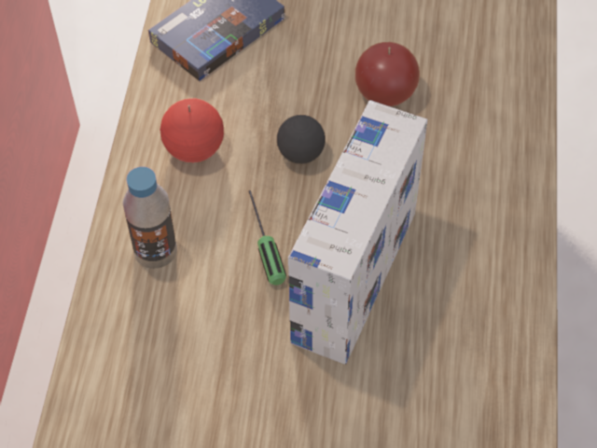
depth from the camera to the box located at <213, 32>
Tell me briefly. I'd estimate 145.5 cm.
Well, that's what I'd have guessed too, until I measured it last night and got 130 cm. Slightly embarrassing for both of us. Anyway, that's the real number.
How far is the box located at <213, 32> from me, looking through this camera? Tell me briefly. Based on your figure, 130 cm.
